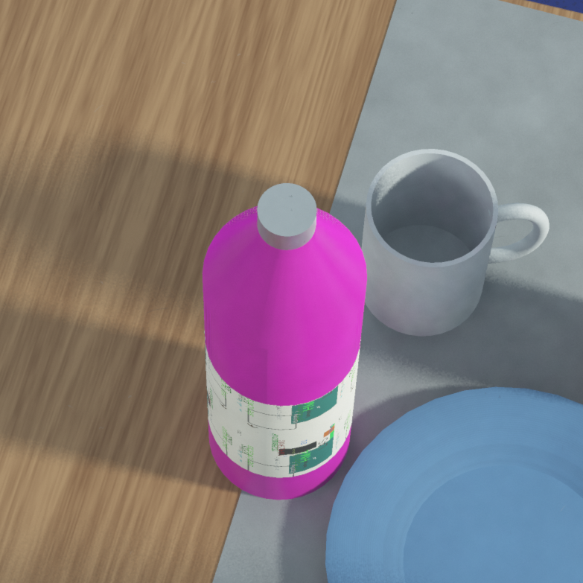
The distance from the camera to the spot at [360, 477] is 1.46 meters.
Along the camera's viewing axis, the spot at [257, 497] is 1.47 meters out.
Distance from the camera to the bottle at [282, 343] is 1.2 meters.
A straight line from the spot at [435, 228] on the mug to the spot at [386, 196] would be 0.07 meters long.
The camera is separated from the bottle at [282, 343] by 1.2 meters.
